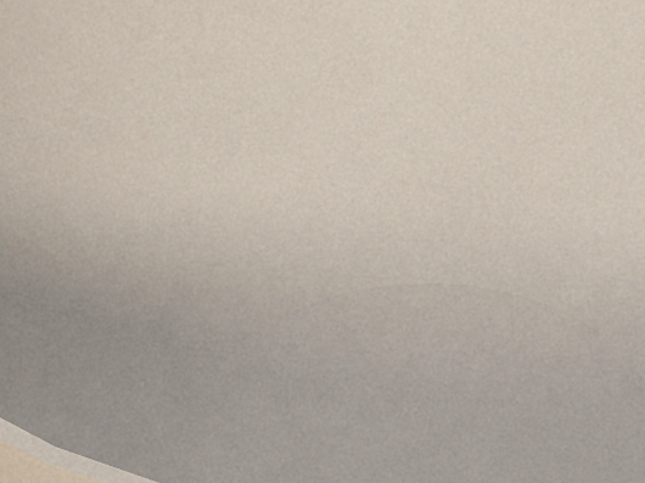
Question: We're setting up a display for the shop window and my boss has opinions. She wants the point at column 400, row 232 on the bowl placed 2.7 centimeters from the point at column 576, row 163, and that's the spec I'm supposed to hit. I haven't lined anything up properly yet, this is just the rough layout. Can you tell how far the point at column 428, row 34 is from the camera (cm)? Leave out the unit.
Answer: 48.5

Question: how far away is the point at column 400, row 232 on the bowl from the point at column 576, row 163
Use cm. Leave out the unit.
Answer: 3.2

